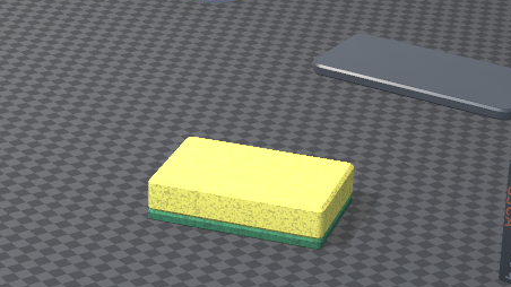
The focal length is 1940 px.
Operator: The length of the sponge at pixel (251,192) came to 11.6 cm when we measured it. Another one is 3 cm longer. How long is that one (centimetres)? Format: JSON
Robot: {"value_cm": 14.6}
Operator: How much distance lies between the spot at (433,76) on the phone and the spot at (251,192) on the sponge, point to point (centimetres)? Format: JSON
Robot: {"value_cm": 26.3}
